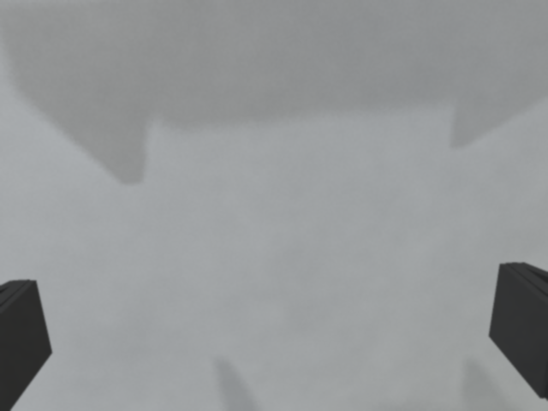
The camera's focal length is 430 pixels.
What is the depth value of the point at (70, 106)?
122 millimetres

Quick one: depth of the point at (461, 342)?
195 millimetres

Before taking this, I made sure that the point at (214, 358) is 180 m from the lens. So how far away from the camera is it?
I think there's been a mix-up: it looks like 176 millimetres, not 180 m.

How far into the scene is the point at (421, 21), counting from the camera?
126 millimetres

